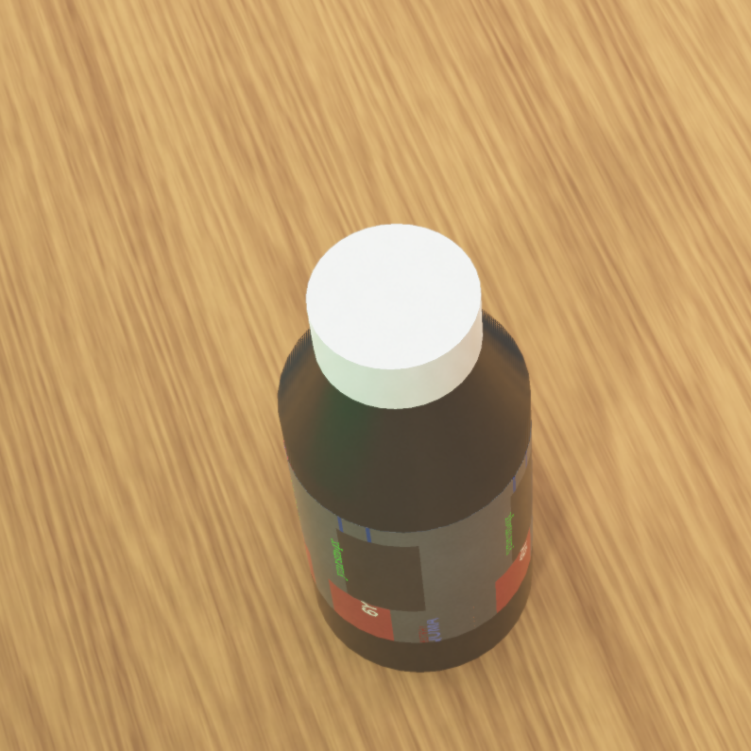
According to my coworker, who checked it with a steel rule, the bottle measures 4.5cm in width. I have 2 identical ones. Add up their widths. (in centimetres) 9cm
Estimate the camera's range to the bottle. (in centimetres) Around 37.4cm
